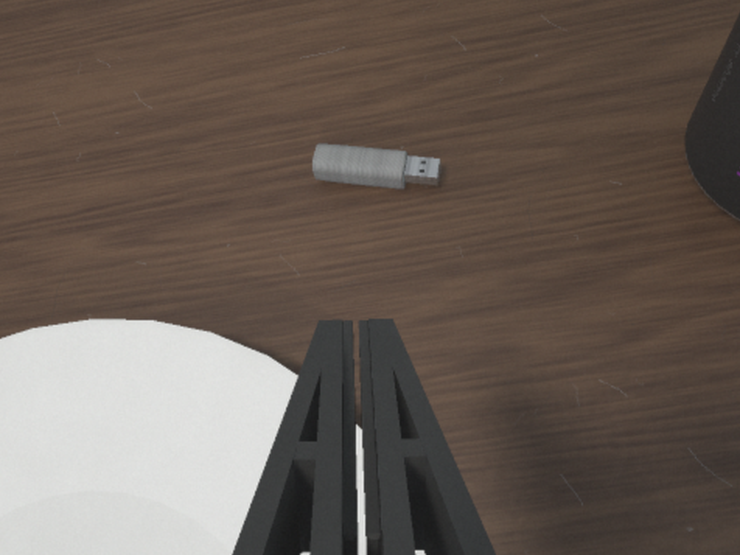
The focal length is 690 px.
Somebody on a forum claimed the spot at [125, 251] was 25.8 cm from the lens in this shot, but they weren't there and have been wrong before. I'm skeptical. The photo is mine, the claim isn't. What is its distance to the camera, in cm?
25.6

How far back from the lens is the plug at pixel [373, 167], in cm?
24.3

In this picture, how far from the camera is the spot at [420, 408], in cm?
7.9

